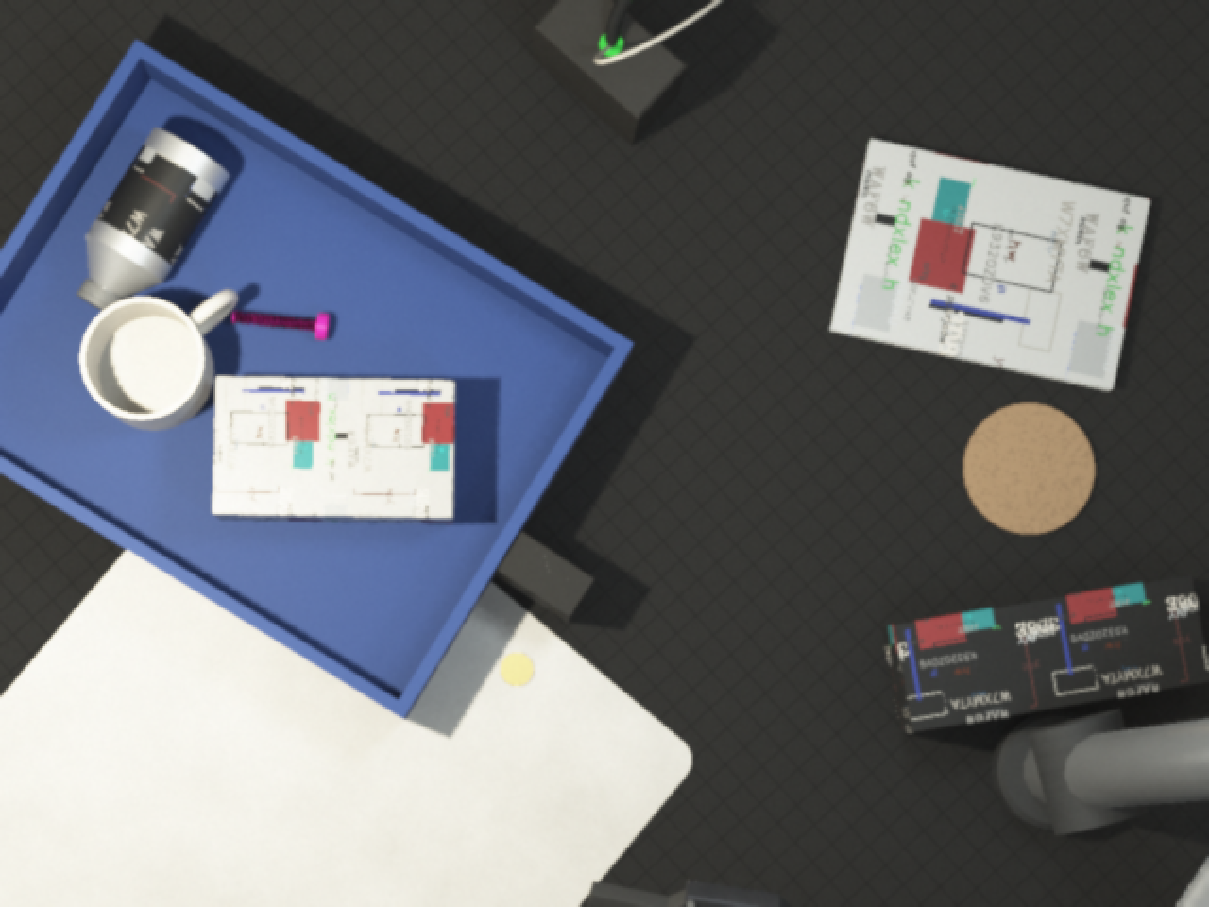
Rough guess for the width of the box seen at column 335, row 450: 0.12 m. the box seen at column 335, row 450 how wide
0.1 m

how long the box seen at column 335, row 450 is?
0.16 m

